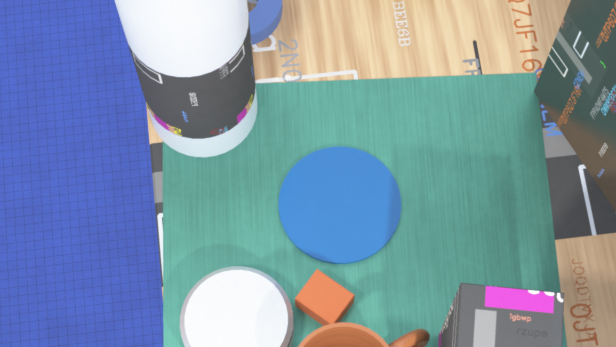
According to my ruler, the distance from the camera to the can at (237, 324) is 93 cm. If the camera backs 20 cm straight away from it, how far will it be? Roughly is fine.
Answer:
113 cm.
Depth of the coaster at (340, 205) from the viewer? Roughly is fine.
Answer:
Around 99 cm.
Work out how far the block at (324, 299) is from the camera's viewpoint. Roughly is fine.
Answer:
Around 95 cm.
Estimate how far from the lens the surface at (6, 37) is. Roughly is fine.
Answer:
Around 200 cm.
